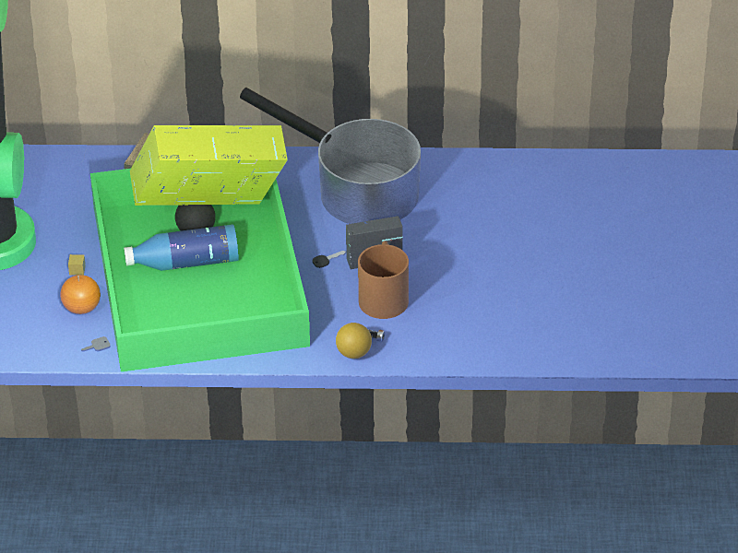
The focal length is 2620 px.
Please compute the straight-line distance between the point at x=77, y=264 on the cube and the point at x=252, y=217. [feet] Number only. 1
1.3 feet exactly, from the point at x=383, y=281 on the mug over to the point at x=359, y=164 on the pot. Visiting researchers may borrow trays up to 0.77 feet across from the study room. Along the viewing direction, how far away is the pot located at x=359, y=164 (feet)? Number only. 14.9
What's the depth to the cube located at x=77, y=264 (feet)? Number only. 14.2
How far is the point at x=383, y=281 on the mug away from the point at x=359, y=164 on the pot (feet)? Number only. 1.3
